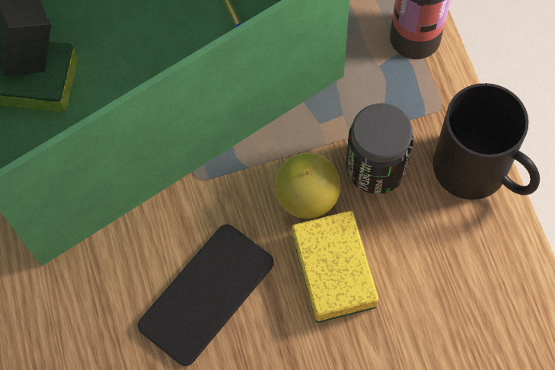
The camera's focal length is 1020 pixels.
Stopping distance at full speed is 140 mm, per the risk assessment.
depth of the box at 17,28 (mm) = 1087
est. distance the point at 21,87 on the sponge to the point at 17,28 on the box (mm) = 82
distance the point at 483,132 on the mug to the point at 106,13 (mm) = 461
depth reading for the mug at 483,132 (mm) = 1141
